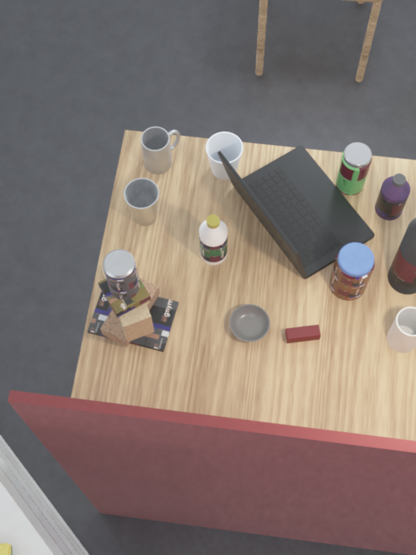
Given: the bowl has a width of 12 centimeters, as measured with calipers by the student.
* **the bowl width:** 12 centimeters
